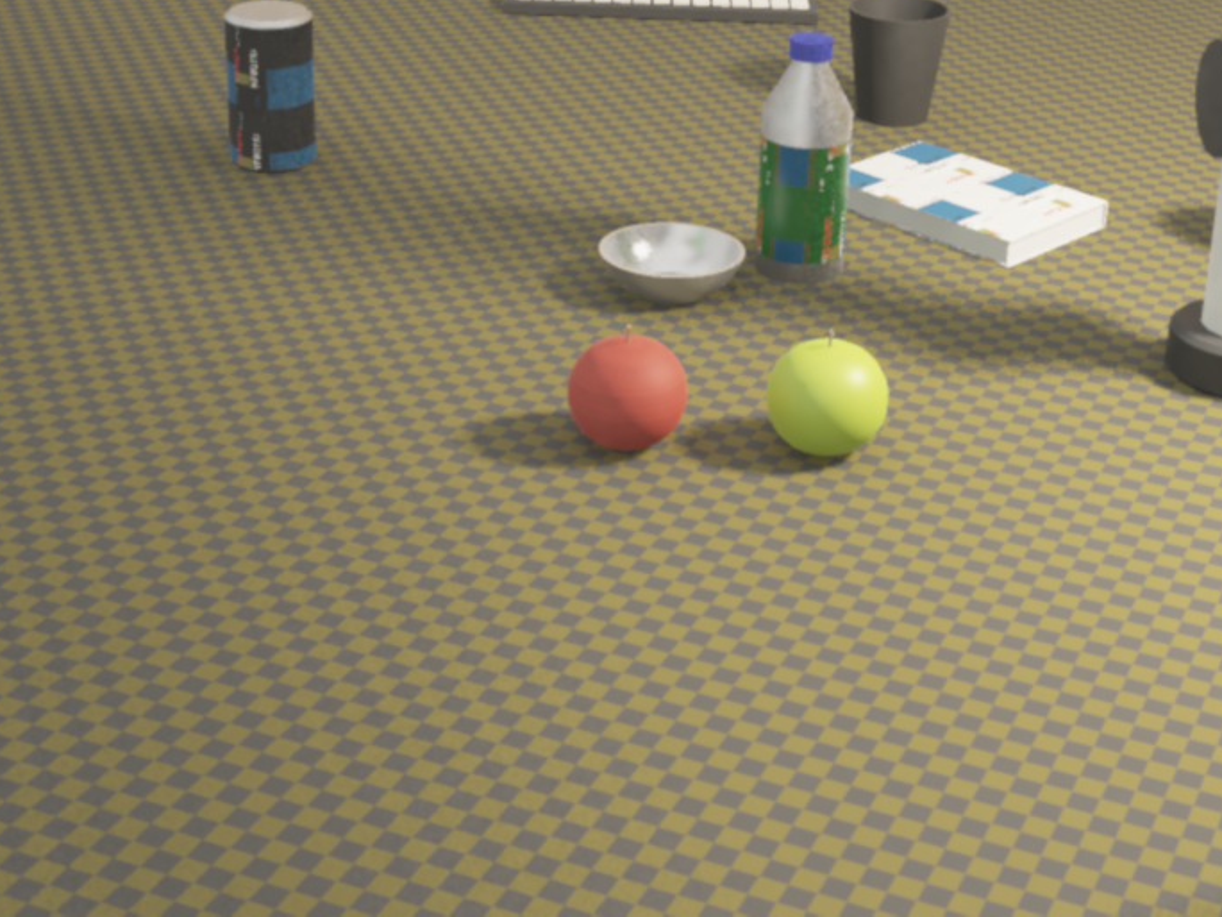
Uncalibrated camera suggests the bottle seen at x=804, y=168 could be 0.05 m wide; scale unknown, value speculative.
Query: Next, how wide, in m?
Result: 0.06 m.
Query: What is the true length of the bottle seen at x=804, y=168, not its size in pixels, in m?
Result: 0.18 m.
